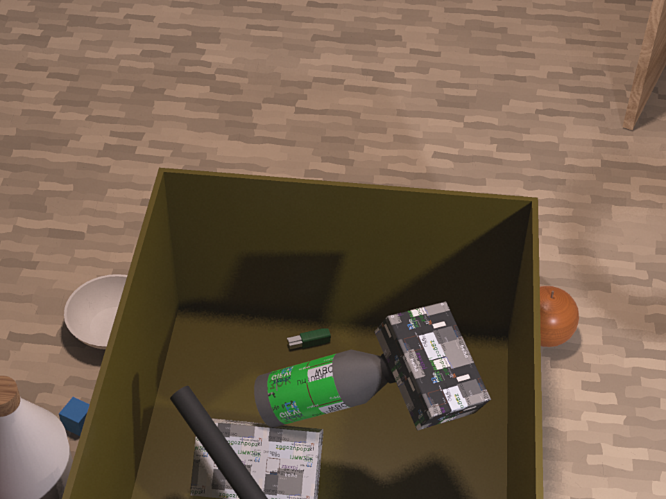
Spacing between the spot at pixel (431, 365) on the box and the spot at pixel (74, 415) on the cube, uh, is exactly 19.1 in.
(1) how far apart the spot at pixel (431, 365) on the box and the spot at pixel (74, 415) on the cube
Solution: 19.1 in
